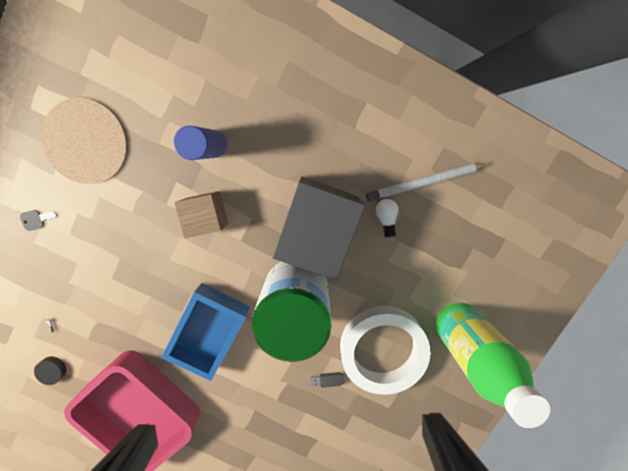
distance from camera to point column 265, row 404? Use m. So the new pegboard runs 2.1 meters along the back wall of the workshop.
0.501
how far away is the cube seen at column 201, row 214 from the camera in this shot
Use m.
0.408
